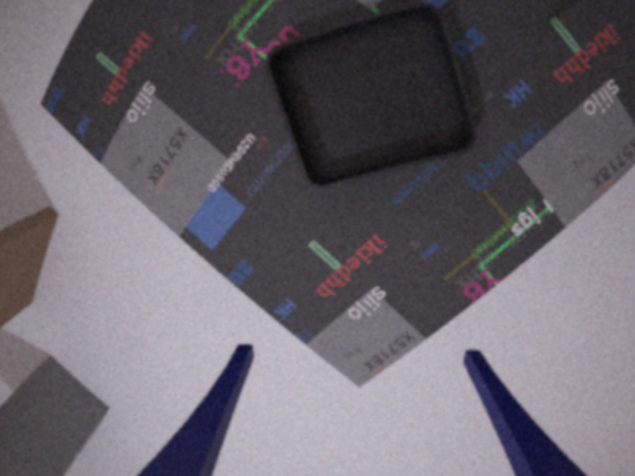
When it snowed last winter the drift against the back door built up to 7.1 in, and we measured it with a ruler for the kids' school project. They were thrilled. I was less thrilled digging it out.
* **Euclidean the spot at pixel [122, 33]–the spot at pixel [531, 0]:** 18 in
